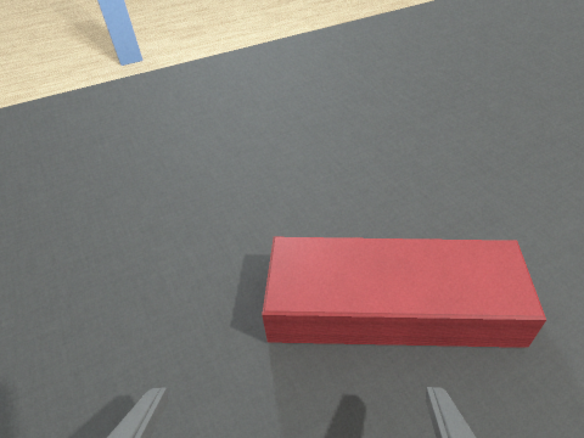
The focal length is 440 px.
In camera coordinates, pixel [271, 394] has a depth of 5.8in.
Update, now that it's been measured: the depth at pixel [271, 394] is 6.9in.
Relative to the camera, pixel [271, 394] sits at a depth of 6.9in.
